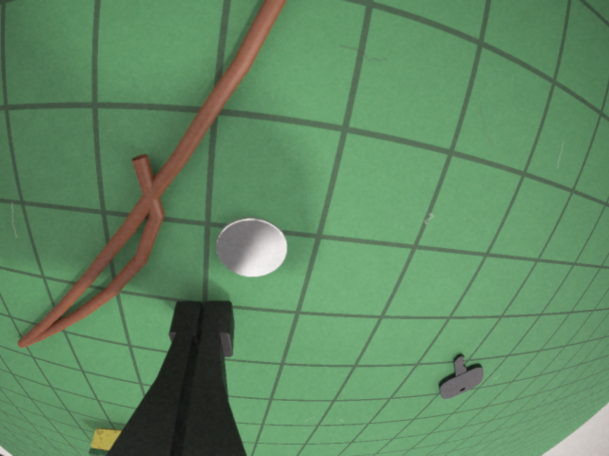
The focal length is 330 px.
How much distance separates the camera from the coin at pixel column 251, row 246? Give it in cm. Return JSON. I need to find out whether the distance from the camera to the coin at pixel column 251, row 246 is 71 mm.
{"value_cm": 9.7}
